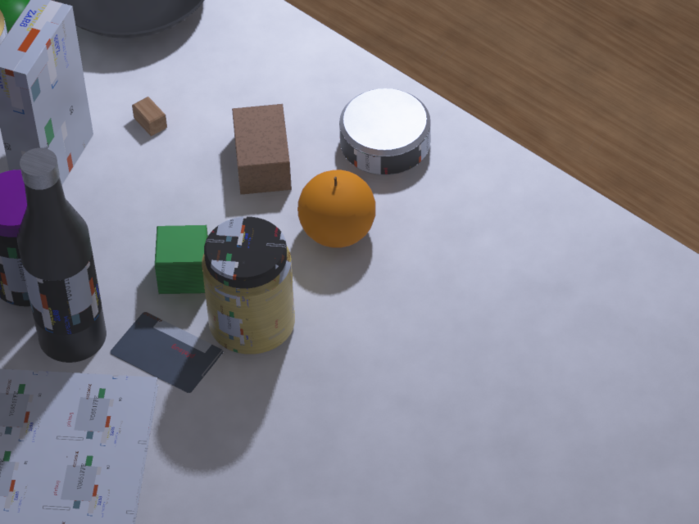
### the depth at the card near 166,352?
about 6.5 feet

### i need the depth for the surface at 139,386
about 6.4 feet

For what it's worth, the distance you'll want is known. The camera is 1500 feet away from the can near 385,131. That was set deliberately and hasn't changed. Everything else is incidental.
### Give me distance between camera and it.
About 6.9 feet, going by the photo. Is 1500 feet a typo?

